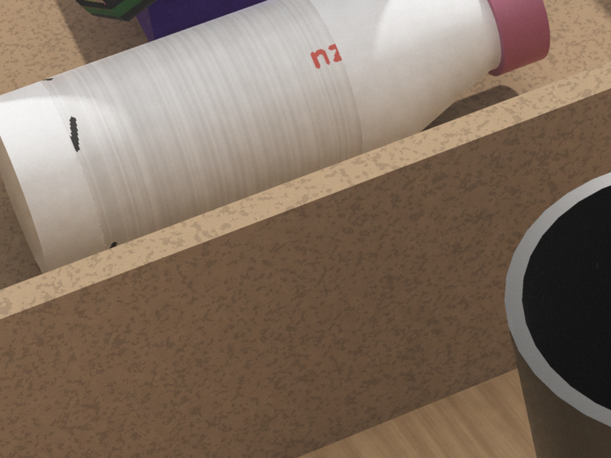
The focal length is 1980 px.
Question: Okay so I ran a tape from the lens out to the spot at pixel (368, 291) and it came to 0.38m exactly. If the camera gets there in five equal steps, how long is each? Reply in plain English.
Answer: That comes to 0.076m.

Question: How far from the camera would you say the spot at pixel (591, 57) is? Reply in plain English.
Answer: The camera is 0.478m from the spot at pixel (591, 57).

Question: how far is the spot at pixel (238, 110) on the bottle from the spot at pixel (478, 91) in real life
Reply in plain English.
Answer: Straight line: 0.074m.

